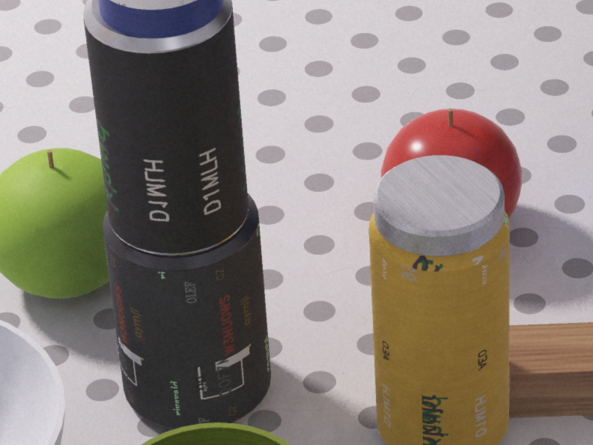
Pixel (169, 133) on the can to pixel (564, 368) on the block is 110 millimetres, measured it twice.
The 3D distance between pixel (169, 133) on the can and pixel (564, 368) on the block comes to 110 millimetres.
